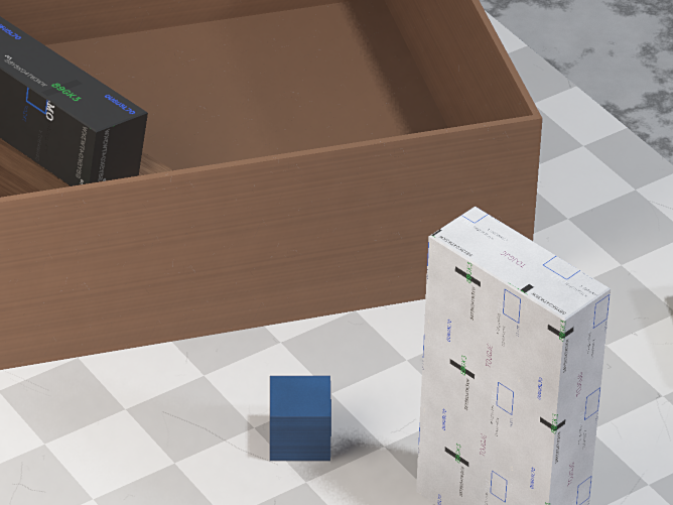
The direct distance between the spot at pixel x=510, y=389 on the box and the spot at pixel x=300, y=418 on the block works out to 0.15m.
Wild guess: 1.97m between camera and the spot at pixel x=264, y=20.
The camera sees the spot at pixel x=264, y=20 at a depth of 2.01m.
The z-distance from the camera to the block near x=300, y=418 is 1.68m.
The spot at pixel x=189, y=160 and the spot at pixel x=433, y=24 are 0.17m apart.
